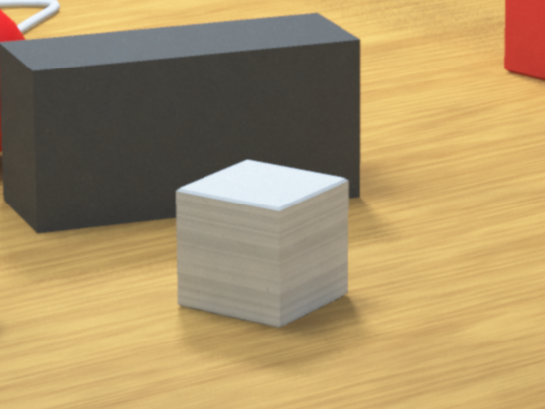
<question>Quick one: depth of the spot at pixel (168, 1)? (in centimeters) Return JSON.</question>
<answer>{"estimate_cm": 157}</answer>
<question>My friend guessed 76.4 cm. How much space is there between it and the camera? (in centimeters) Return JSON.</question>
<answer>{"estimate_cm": 157}</answer>
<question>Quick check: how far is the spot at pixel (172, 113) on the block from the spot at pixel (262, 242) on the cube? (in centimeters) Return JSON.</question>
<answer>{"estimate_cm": 13.3}</answer>
